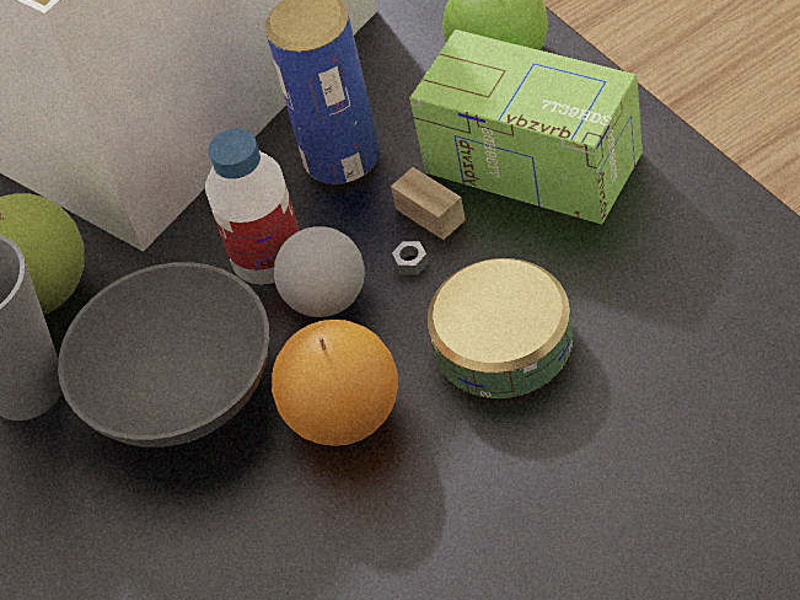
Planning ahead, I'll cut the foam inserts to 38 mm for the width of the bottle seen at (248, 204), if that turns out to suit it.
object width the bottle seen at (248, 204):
47 mm.
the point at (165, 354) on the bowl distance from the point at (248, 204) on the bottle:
113 mm.
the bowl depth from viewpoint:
1124 mm.
